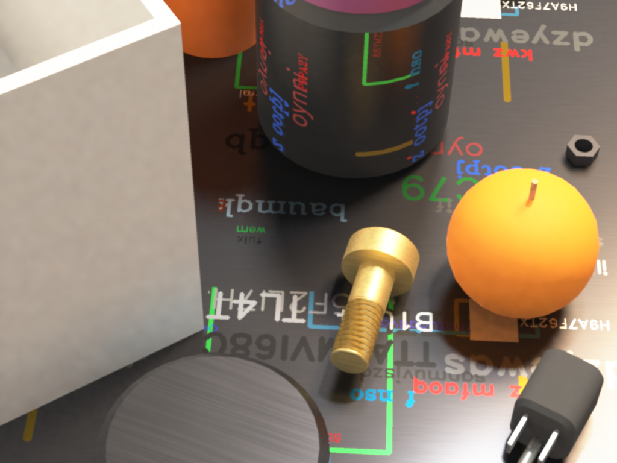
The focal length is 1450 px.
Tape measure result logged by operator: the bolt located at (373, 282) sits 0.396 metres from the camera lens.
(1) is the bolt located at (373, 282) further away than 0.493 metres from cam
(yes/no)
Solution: no
